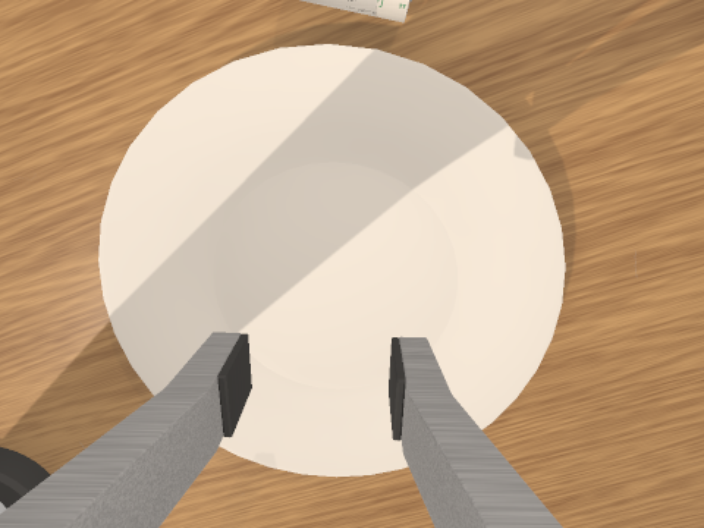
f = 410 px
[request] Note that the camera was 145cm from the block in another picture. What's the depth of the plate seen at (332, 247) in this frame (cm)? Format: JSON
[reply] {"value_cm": 24}
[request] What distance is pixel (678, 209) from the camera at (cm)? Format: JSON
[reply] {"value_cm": 23}
